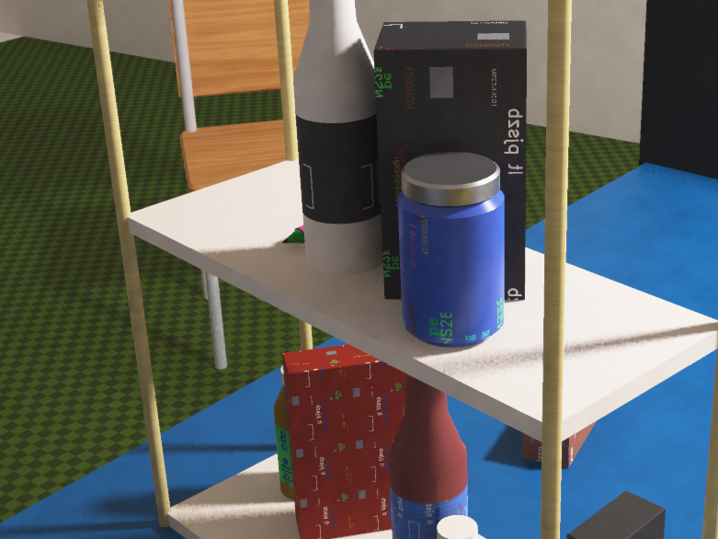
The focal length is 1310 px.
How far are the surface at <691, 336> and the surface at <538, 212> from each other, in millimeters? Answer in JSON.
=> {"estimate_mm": 3053}
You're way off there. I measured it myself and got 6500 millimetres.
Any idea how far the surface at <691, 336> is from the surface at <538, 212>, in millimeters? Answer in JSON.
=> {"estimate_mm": 6500}
